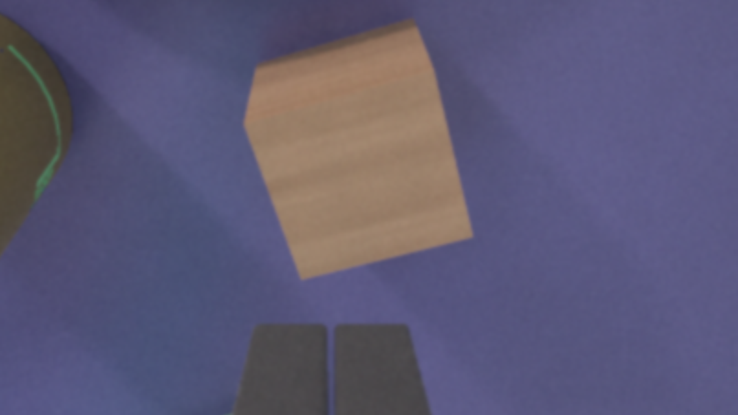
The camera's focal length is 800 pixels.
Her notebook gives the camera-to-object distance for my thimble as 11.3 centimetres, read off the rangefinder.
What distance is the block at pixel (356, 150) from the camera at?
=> 16.3 centimetres
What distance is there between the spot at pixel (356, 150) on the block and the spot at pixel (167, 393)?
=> 11.9 centimetres
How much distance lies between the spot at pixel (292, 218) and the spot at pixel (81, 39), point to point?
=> 7 centimetres
